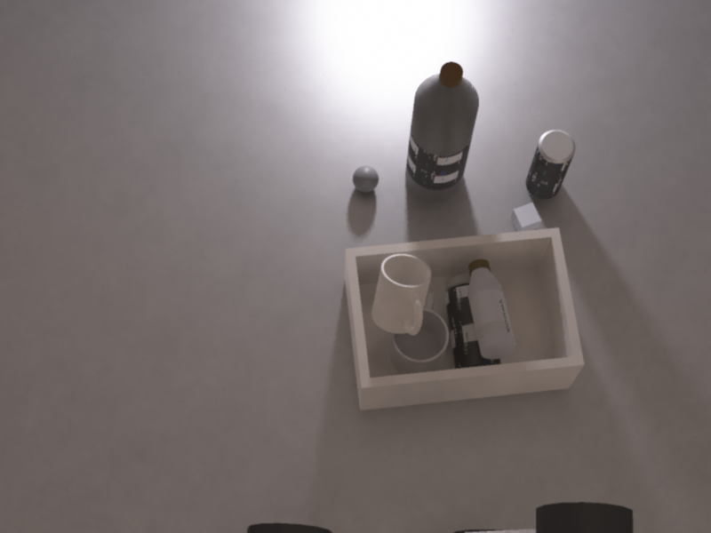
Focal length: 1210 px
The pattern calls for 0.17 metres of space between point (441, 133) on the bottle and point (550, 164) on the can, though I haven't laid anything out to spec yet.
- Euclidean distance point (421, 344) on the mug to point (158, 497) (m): 0.43
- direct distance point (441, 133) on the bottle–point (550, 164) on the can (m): 0.19
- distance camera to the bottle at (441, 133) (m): 1.63
